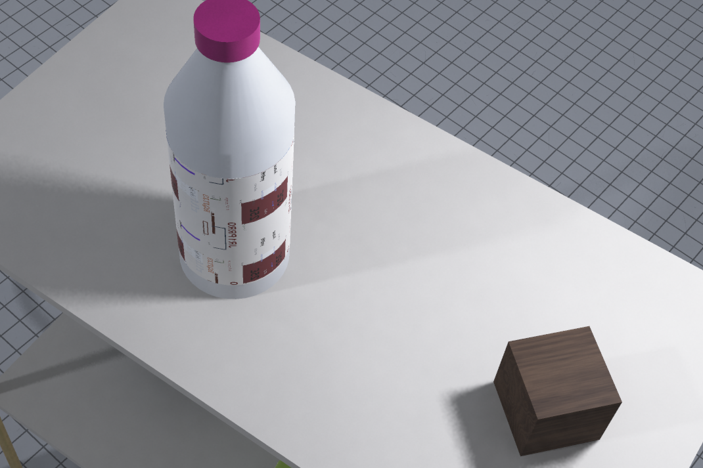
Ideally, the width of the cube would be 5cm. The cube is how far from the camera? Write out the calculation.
Physical span: about 6.2 cm
Opposite edges: (501, 401), (611, 378)
Apparent span = sqrt((611 - 501)^2 + (401 - 378)^2) = 112 px
Focal length: about 1110 px
Distance from the camera = focal length * physical span / apparent span = 1110 * 6.2 / 112 = 61.4 cm
